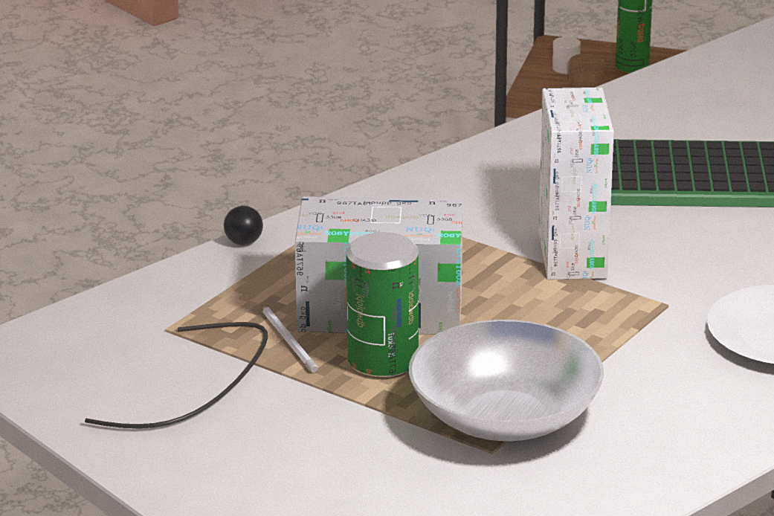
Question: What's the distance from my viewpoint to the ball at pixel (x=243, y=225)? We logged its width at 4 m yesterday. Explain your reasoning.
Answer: 4 m can't be right, so I'll go by the picture.
Real size ≈ 3.9 cm
Opposite edges: (224, 225), (262, 225)
Size in the image = 262 − 224 = 38 px
Focal length ≈ 2580 px
Depth = focal length × real size ÷ size in the image = 2580 × 3.9 ÷ 38 = 264.8 cm
